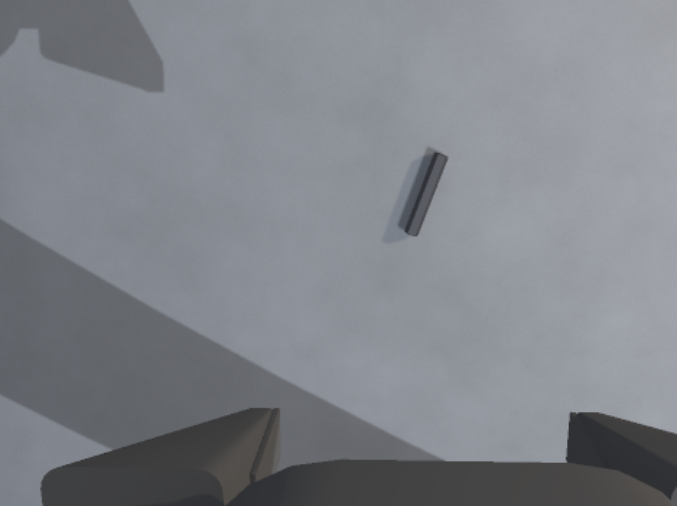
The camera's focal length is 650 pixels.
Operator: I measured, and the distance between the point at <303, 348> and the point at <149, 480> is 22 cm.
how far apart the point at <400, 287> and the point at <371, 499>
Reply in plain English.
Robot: In the real scene, the point at <400, 287> and the point at <371, 499> are separated by 23.1 cm, point to point.
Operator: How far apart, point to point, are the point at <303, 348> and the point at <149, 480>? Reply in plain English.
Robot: In the real scene, the point at <303, 348> and the point at <149, 480> are separated by 22 cm, point to point.
